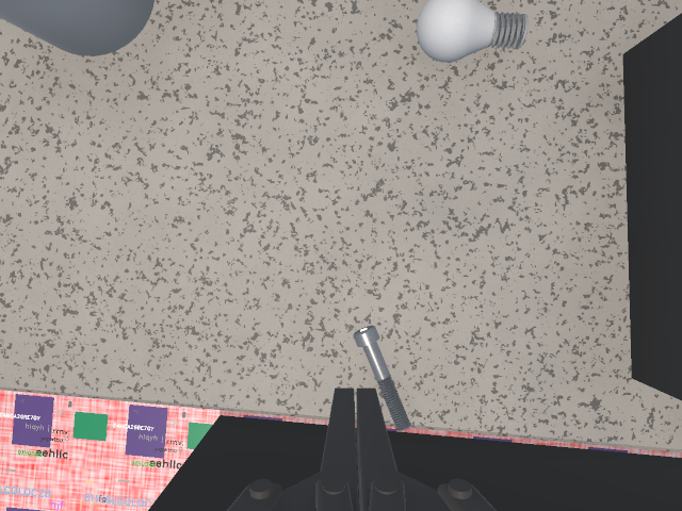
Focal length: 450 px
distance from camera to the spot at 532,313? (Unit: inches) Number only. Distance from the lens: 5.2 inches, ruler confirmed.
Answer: 5.2
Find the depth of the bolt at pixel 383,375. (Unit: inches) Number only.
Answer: 5
